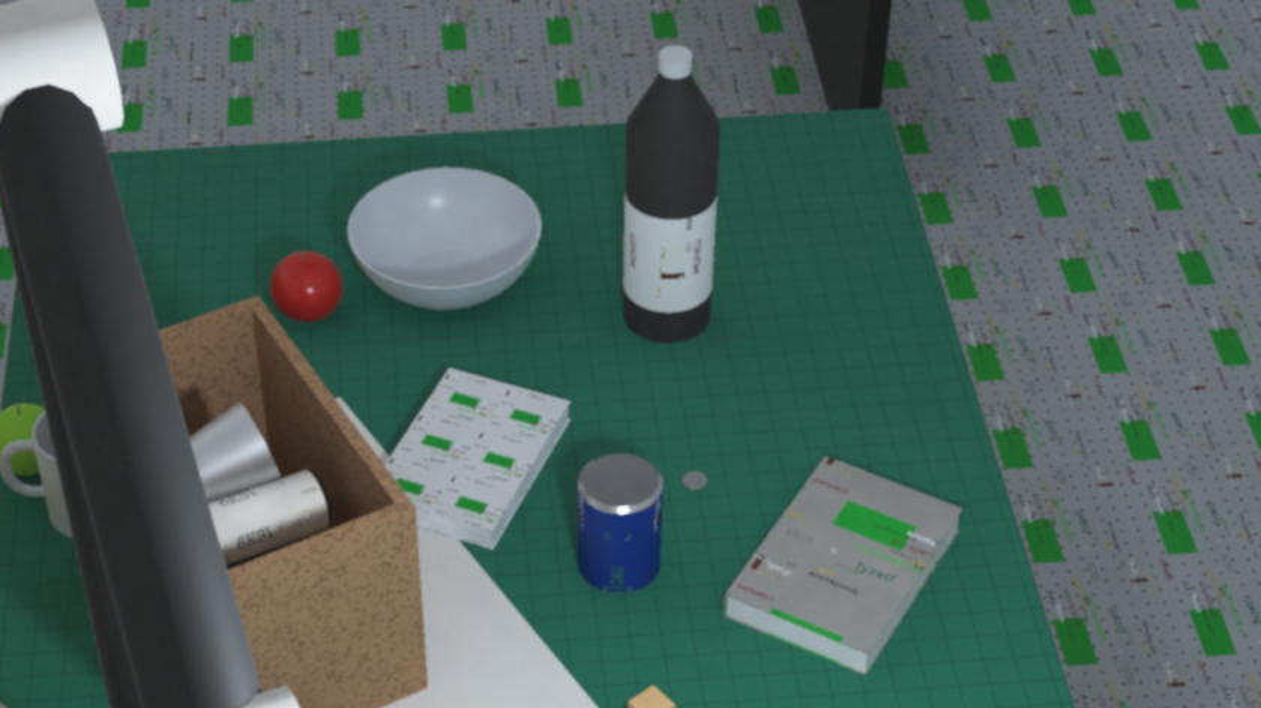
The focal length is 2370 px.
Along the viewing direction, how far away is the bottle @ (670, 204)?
2.23m
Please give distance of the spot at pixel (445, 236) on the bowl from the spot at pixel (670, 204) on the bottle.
0.32m
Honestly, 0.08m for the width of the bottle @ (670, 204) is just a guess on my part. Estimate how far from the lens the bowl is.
2.46m
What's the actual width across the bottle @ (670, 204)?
0.09m
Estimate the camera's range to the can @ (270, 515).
1.95m
